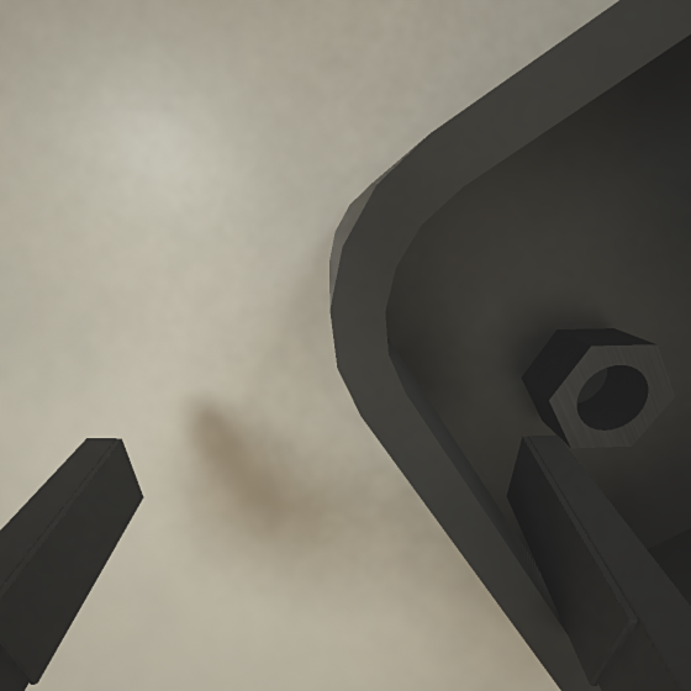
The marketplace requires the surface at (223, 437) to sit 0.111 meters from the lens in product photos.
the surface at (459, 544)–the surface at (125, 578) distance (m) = 0.144
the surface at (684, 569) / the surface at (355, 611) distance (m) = 0.123
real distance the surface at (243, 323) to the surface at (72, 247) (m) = 0.052
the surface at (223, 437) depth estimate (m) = 0.132
